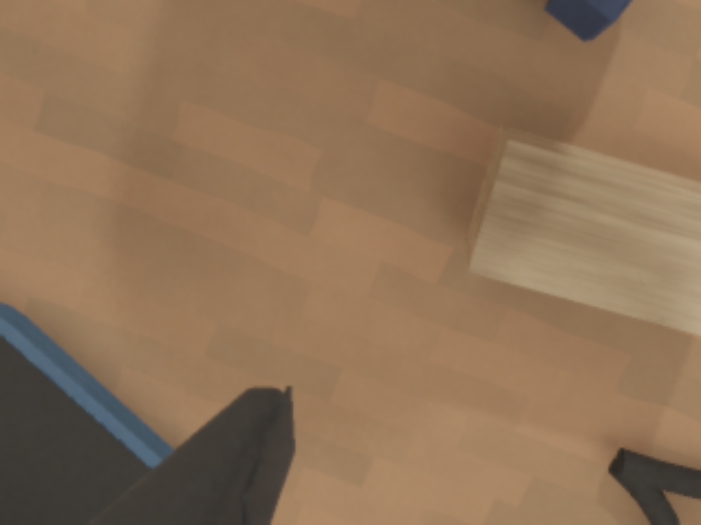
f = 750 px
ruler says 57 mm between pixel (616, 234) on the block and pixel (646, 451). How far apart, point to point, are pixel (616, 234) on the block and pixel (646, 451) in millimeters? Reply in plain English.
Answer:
The straight-line distance between pixel (616, 234) on the block and pixel (646, 451) is 57 mm.
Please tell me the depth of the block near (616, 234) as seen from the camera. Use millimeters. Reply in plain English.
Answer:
The block near (616, 234) is at a depth of 123 mm.
